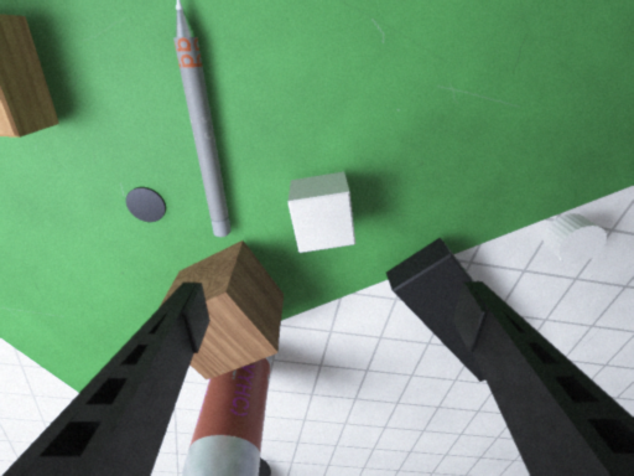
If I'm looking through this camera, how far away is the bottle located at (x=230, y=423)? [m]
Approx. 0.19 metres
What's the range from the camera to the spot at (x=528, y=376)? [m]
Approx. 0.08 metres
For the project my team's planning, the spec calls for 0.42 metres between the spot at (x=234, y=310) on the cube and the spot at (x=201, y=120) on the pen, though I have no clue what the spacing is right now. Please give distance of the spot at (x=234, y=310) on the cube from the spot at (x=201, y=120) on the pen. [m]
Approx. 0.1 metres
